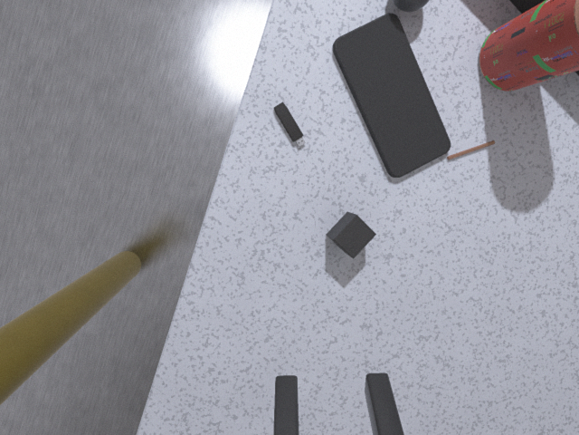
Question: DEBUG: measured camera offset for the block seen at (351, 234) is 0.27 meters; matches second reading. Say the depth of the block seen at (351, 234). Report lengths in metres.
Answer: 0.27

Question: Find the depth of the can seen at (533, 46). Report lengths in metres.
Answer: 0.24

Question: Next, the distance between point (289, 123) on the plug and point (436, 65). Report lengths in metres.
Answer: 0.122

